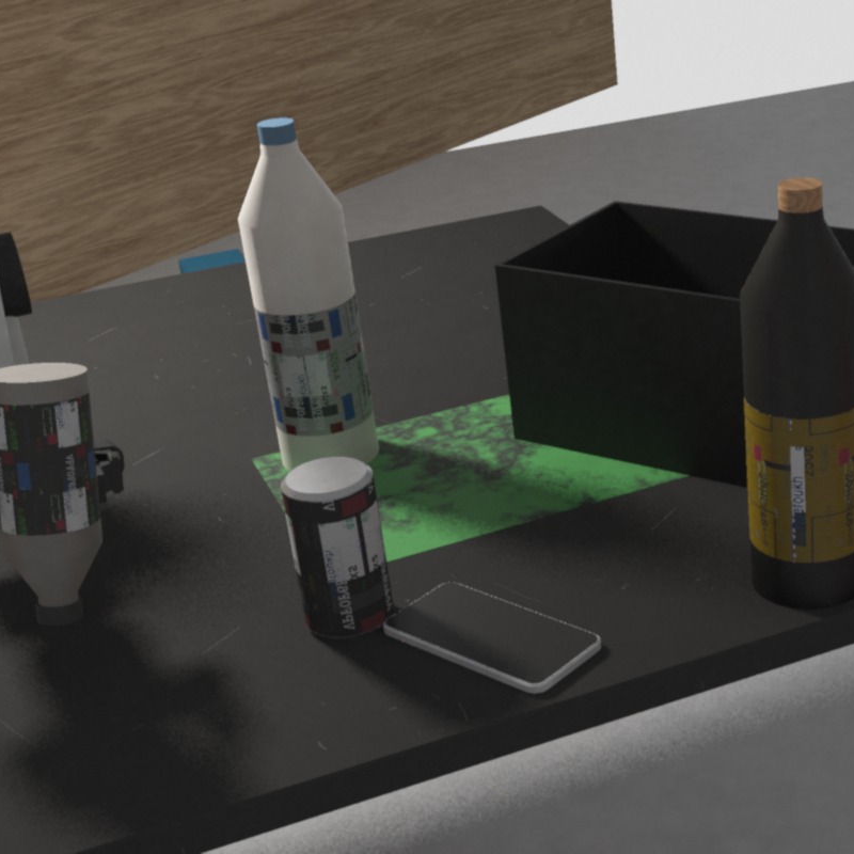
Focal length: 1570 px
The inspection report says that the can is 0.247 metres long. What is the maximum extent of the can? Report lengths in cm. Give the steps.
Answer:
Real span = 24.7 cm (from the question)
Answer: 24.7 cm
